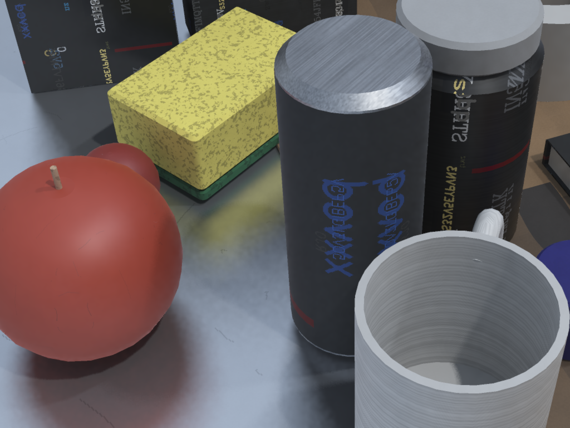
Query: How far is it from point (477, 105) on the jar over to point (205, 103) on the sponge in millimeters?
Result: 146 mm.
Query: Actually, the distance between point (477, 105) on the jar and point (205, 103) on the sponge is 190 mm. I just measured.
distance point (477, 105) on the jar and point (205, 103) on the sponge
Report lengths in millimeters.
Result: 190 mm.
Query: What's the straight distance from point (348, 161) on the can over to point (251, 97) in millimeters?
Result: 197 mm.
